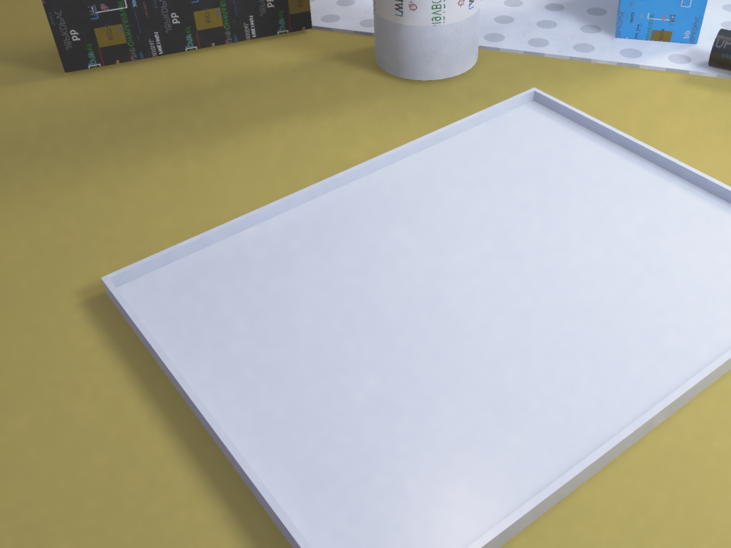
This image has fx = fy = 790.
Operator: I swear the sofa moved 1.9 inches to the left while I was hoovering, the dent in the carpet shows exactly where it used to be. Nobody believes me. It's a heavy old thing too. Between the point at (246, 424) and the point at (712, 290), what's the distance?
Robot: approximately 9.1 inches
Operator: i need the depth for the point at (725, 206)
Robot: approximately 17 inches
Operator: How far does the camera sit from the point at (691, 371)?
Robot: approximately 13.5 inches
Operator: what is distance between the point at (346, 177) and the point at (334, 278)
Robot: approximately 3.3 inches
